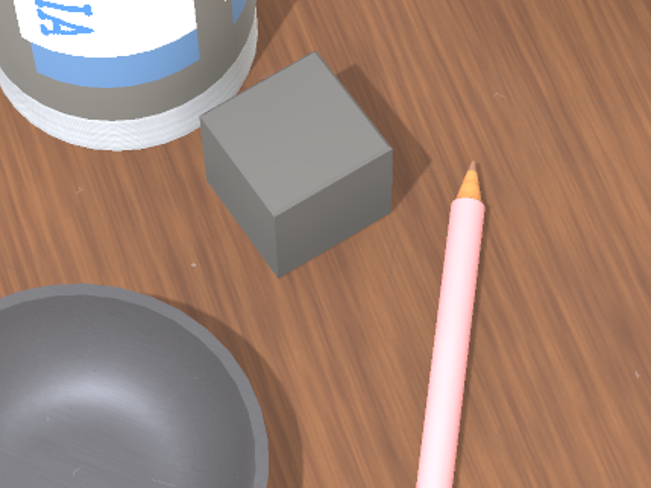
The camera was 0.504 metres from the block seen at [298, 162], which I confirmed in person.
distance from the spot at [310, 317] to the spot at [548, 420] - 0.052 metres
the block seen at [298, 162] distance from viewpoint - 0.504 metres
